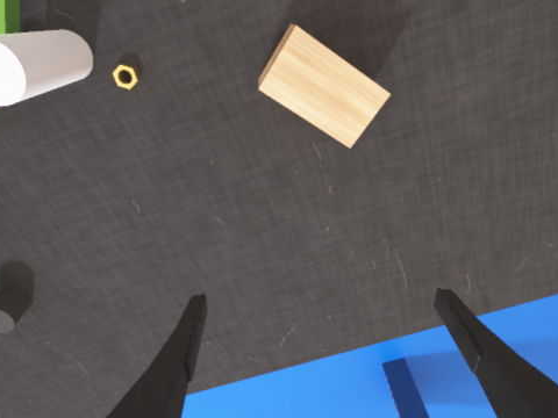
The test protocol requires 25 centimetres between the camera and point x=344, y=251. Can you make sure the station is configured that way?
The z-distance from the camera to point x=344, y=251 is 30.7 centimetres.
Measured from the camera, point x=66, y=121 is 24.8 centimetres away.
